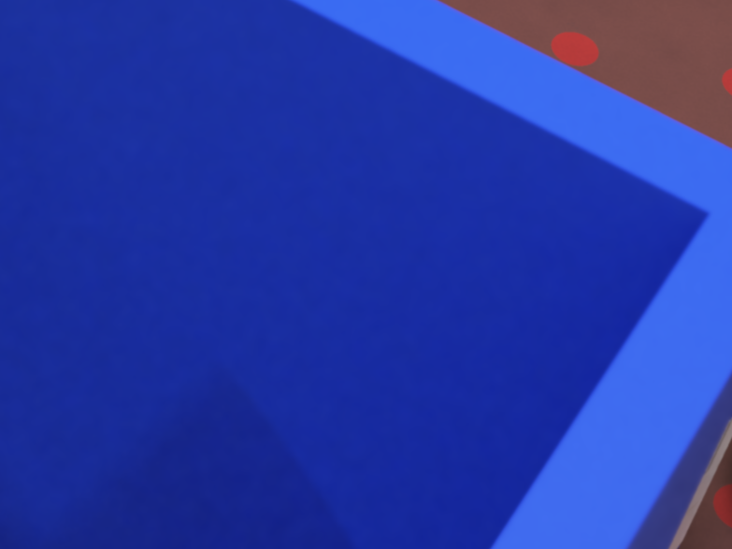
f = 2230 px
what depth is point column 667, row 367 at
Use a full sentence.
Seen from the camera, point column 667, row 367 lies at a depth of 28 cm.
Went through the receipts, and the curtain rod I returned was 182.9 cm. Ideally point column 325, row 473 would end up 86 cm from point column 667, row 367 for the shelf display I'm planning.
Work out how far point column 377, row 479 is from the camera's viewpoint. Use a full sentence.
The range from the camera to point column 377, row 479 is 37.4 cm.
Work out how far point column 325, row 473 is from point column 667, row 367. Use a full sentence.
Between point column 325, row 473 and point column 667, row 367, the distance is 11.2 cm.
